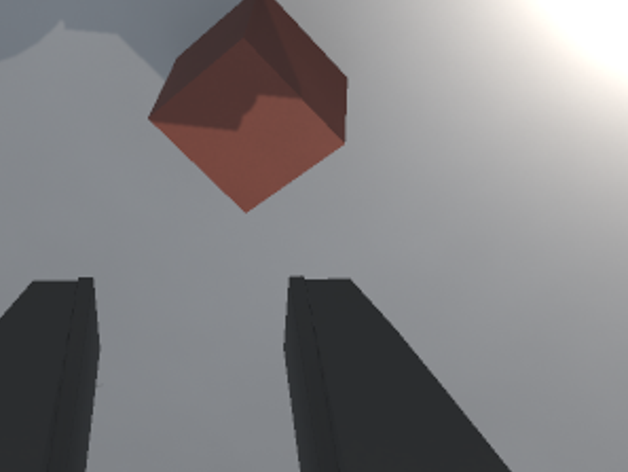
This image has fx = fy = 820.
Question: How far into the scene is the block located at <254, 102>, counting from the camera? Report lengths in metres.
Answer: 0.17 m

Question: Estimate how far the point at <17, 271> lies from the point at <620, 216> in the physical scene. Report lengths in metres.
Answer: 0.17 m

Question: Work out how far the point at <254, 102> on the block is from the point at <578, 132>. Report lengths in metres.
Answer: 0.08 m

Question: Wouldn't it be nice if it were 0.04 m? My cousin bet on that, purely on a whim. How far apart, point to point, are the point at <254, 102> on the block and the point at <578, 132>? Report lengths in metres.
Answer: 0.08 m

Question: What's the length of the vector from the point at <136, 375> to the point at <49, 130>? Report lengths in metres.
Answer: 0.09 m

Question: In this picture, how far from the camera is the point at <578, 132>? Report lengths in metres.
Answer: 0.2 m

